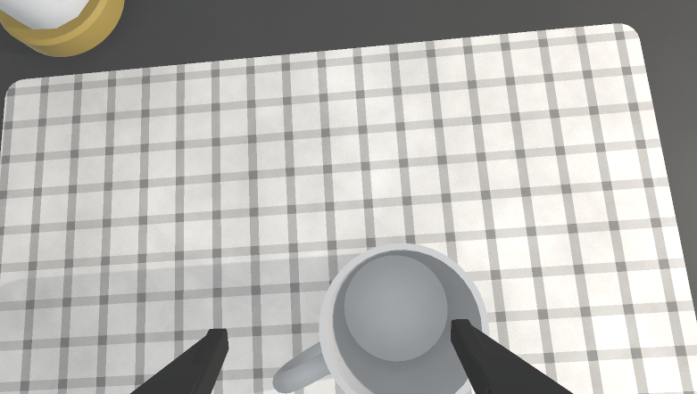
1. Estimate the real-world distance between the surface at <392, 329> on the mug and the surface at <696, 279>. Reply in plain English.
From the surface at <392, 329> on the mug to the surface at <696, 279> it is 19.4 cm.
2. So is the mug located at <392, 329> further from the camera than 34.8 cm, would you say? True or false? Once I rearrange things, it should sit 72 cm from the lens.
False
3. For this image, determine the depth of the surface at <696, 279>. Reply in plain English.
The range from the camera to the surface at <696, 279> is 26.9 cm.
